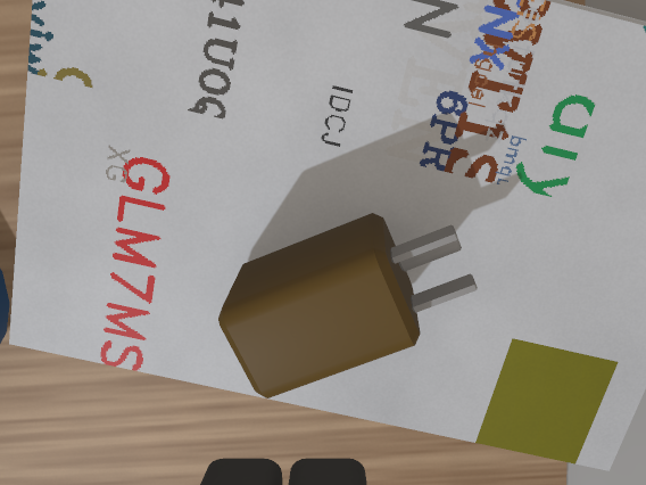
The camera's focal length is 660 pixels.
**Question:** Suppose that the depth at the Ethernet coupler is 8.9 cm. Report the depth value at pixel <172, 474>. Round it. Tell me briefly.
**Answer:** Pixel <172, 474> is at a depth of 22 cm.

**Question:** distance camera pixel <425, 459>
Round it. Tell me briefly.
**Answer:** Along the camera's viewing axis, pixel <425, 459> is 21 cm out.

